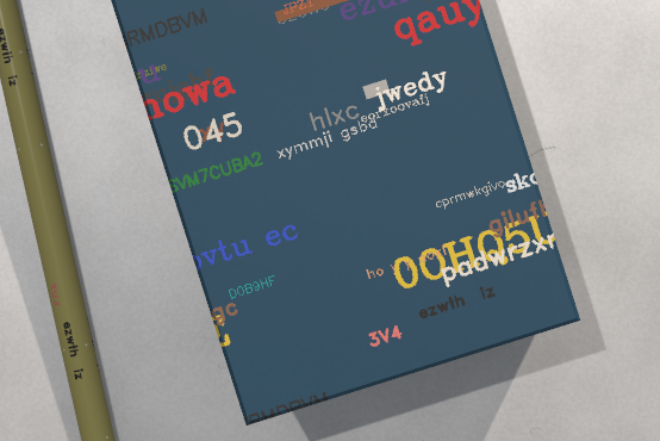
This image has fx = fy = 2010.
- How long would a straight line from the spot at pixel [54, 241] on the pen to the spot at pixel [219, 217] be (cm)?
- 7.4 centimeters
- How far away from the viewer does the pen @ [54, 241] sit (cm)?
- 45.4 centimeters
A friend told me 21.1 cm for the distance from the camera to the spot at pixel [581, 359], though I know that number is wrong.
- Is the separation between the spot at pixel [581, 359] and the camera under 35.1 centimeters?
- no
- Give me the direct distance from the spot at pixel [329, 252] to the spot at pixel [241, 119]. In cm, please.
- 3.1 centimeters
